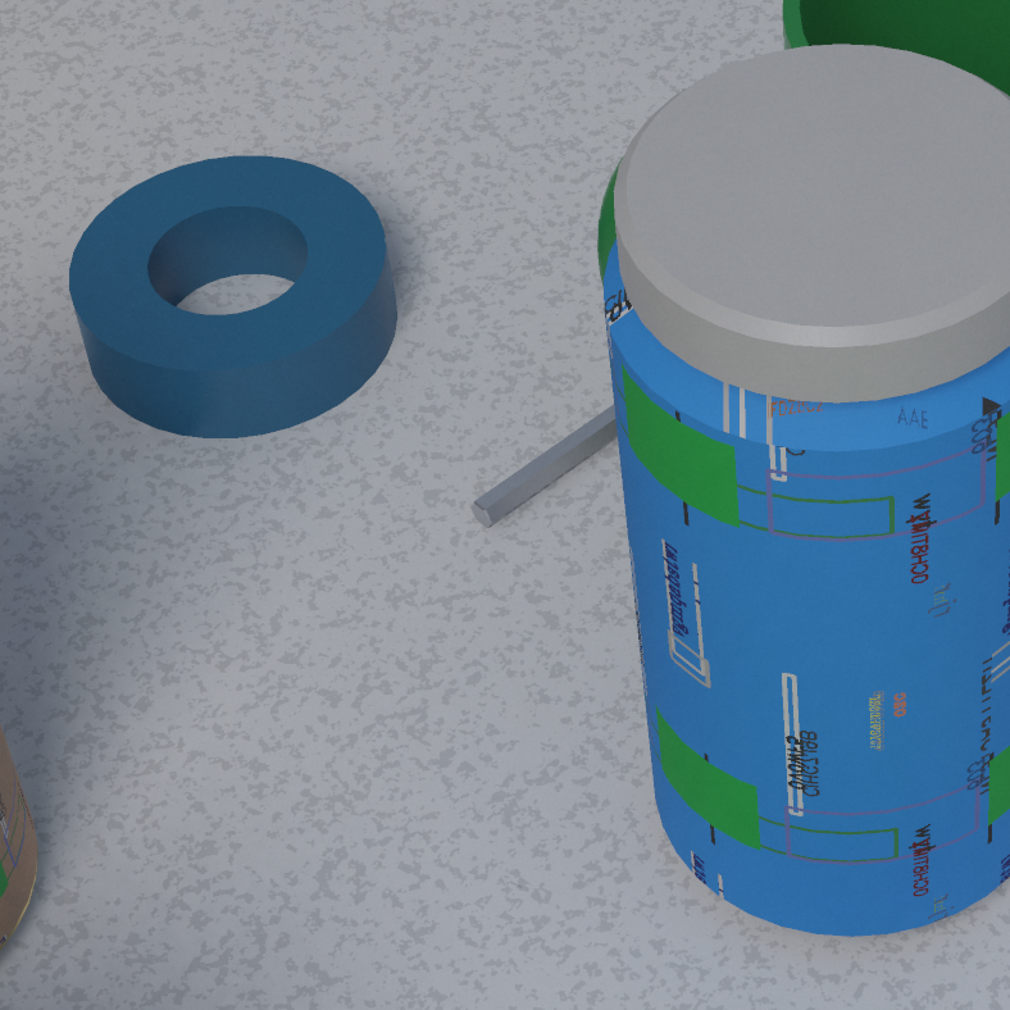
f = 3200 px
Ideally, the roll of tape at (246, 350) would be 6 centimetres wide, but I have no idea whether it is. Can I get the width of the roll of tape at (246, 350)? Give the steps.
Distance ~ 63.5 cm
Endpoints: (82, 335), (387, 258)
Span in the image = sqrt((387 - 82)**2 + (335 - 258)**2) = 315 px
Actual span = distance * span in the image / focal length = 63.5 * 315 / 3200 = 6.3 cm
